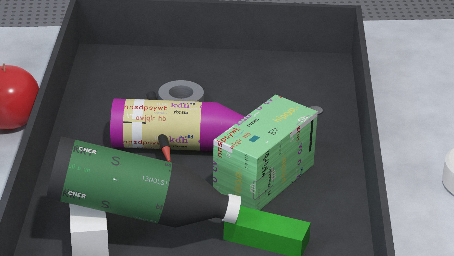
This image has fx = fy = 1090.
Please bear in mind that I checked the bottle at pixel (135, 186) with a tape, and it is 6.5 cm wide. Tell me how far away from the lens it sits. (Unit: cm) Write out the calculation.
Real size ≈ 6.5 cm, as given
Edge pixels: (138, 219), (153, 158)
Apparent size = √((153 - 138)² + (219 - 158)²) = 63 px
Distance from the camera = focal length × real size / apparent size = 1090 × 6.5 / 63 = 112.5 cm
